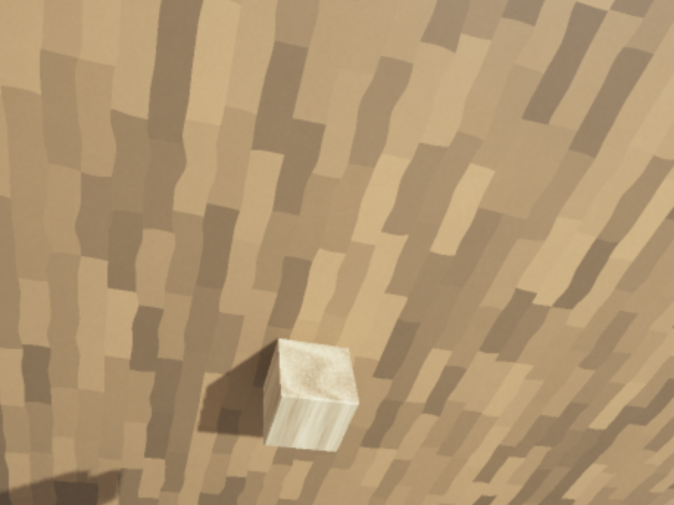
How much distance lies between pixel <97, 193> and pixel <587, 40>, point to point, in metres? 0.152 m
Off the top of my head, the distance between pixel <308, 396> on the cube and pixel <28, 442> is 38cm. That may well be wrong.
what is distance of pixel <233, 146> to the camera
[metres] 0.156 m
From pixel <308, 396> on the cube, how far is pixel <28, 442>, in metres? 0.134 m
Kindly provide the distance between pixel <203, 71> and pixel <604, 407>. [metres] 0.232 m
